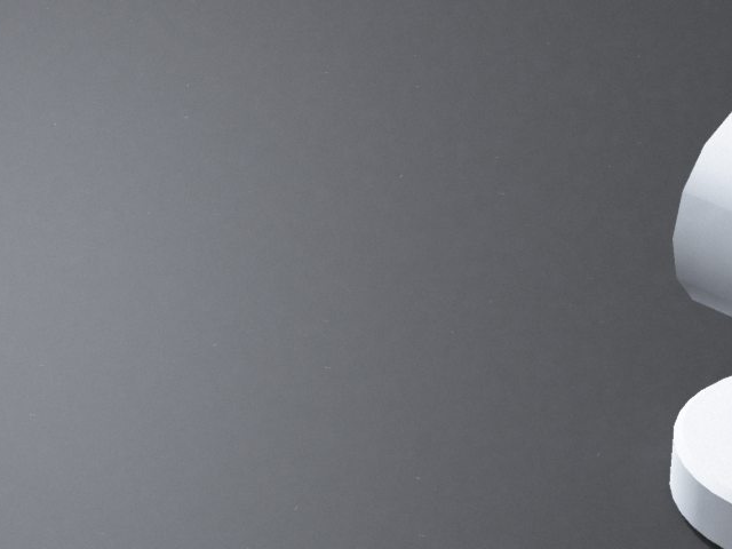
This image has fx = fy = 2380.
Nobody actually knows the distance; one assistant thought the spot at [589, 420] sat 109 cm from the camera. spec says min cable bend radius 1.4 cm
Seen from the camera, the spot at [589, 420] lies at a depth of 123.1 cm.
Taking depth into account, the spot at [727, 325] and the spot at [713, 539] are 21 cm apart.
